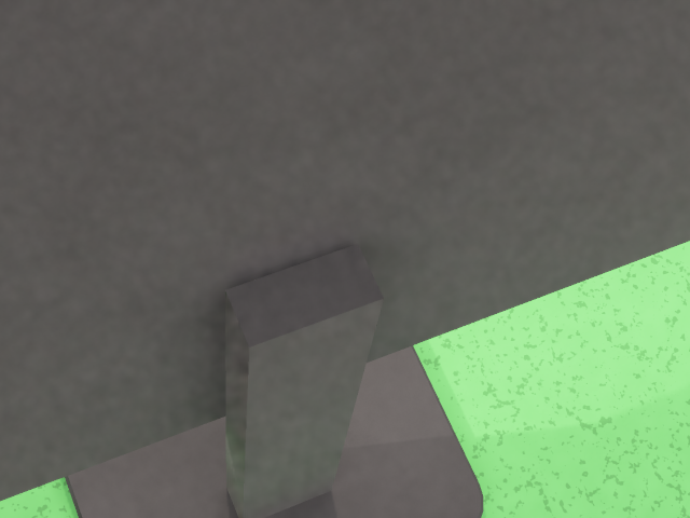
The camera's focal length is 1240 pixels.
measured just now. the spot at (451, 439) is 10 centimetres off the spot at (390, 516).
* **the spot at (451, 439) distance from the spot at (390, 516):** 10 centimetres.
